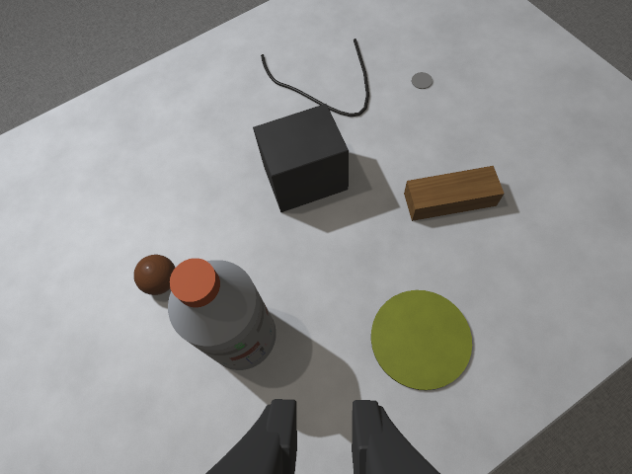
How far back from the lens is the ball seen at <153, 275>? 17.3 inches.
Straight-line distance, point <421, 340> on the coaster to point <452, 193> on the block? 5.9 inches.
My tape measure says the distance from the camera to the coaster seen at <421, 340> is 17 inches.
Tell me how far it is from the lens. 17 inches.
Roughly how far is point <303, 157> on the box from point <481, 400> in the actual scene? 10.6 inches.
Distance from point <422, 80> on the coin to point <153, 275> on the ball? 14.9 inches.
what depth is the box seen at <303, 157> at 17.3 inches.
